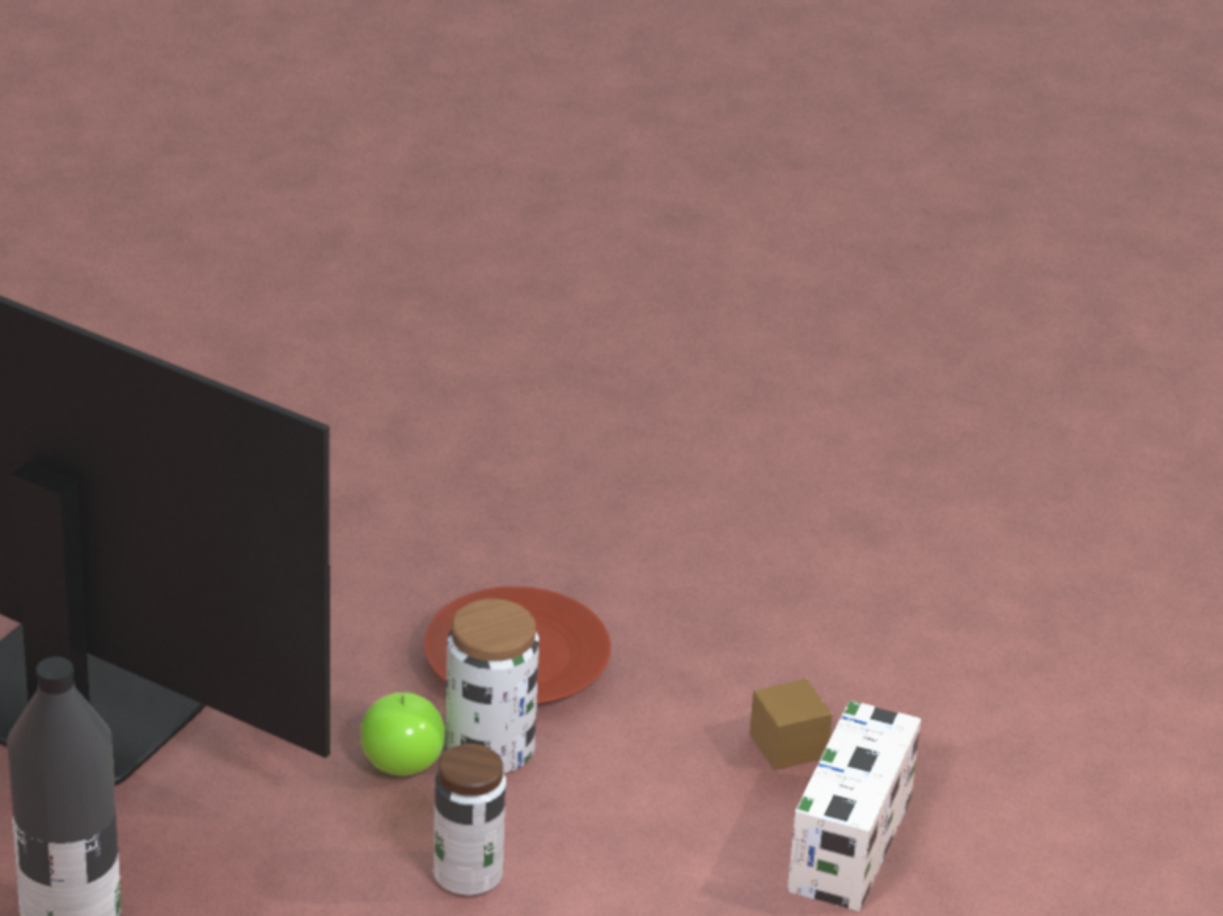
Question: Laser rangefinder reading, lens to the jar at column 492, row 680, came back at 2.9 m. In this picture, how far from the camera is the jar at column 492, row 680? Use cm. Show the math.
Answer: Distance from the camera ≈ 290.0 cm (given)
There's nothing to calculate: the depth is 290.0 cm.
